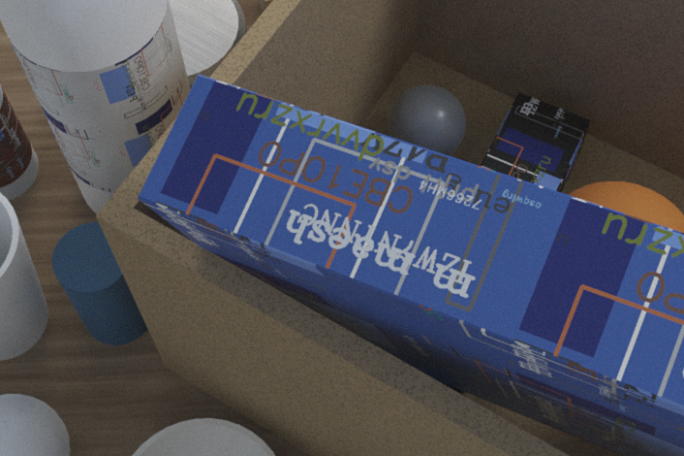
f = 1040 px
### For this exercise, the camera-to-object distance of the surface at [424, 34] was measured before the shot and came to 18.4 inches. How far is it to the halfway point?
9.2 inches.

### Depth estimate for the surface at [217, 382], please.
Roughly 15.2 inches.

